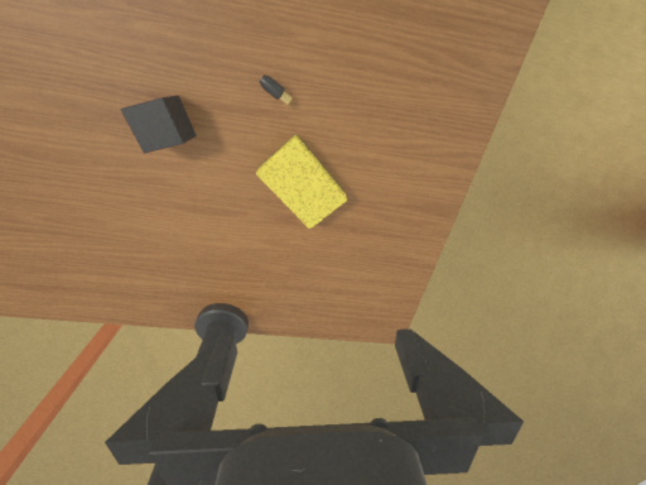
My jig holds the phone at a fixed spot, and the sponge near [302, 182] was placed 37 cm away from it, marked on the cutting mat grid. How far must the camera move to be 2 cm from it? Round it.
35 cm.
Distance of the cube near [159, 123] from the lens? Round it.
~31 cm.
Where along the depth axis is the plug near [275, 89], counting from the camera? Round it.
~33 cm.
